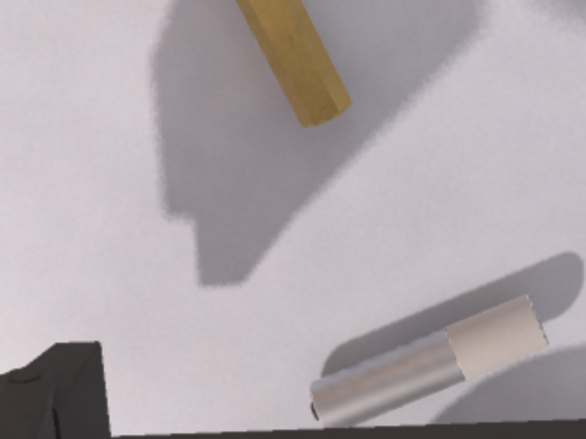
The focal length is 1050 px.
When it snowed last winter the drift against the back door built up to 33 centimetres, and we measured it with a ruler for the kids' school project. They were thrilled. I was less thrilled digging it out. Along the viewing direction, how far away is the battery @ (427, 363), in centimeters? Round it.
19 centimetres
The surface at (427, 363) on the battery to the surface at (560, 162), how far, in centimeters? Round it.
4 centimetres
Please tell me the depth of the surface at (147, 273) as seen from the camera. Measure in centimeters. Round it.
20 centimetres
